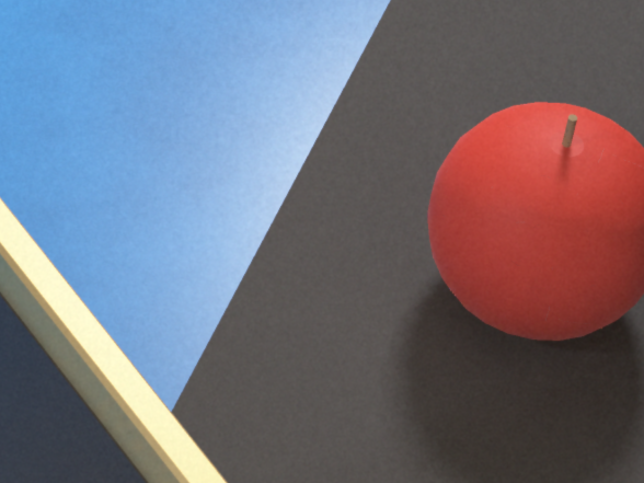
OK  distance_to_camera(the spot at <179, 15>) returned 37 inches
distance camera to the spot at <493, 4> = 38 inches
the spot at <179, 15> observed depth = 37 inches
